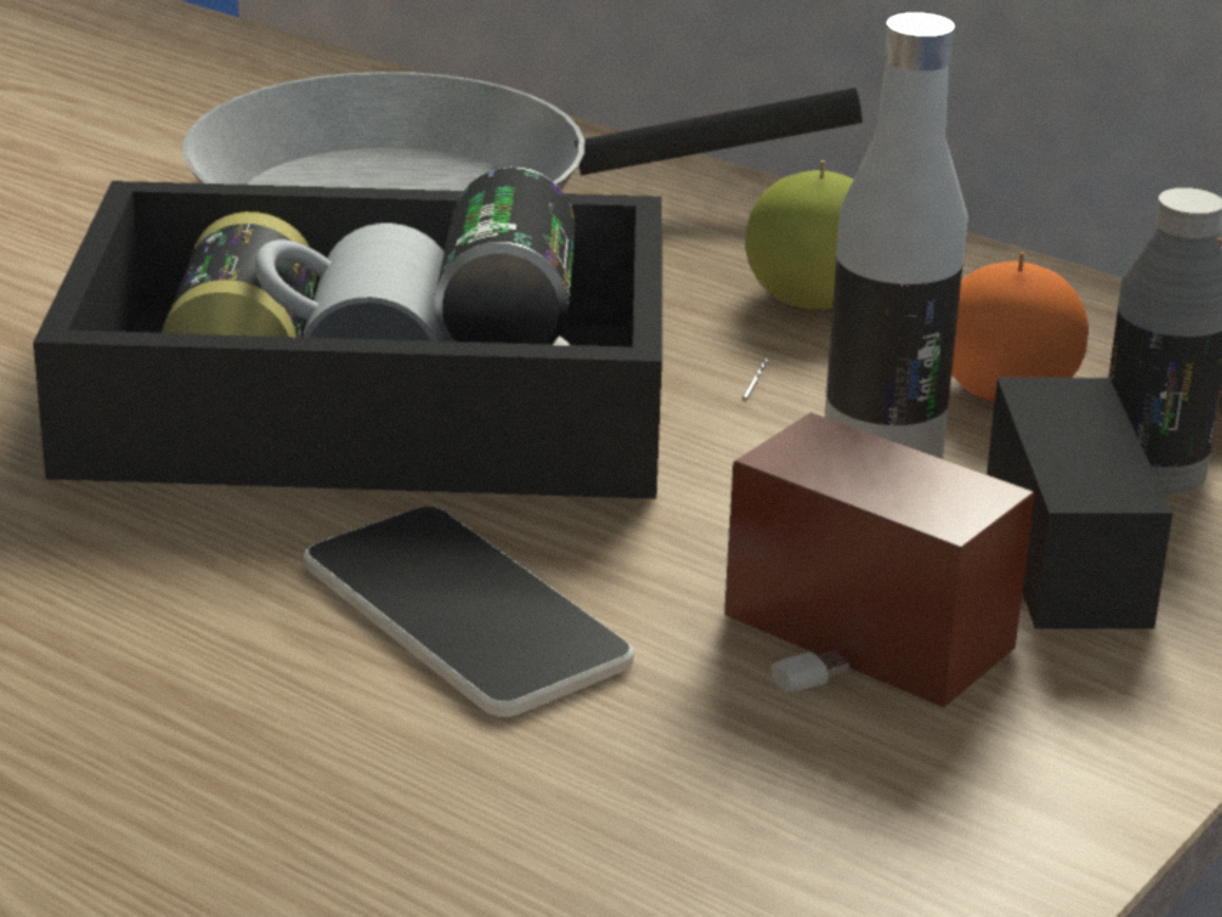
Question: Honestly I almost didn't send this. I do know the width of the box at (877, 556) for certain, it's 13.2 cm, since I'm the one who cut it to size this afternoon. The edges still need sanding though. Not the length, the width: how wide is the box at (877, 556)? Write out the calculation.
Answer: Physical size = 13.2 cm (given)
There's nothing to calculate: the width is 13.2 cm.
